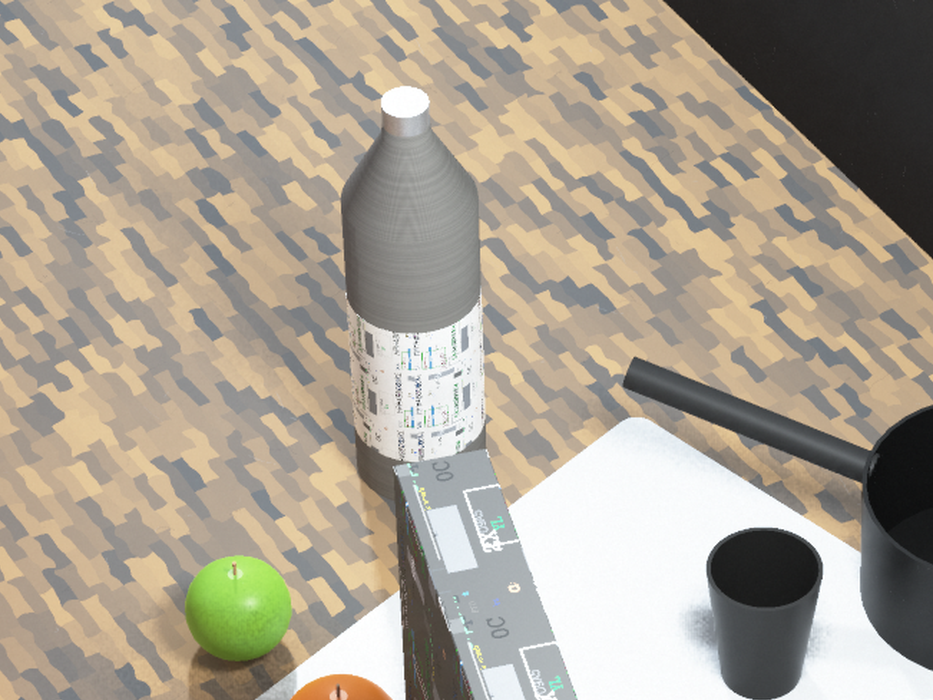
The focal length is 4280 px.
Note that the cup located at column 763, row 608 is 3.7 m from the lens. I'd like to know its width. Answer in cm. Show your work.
Distance from the camera ≈ 370.0 cm (given)
Edge pixels: (714, 620), (816, 605)
Span in pixels = √((816 − 714)² + (620 − 605)²) = 103 px
True span = distance from the camera × span in pixels / focal length = 370.0 × 103 / 4280 = 8.9 cm
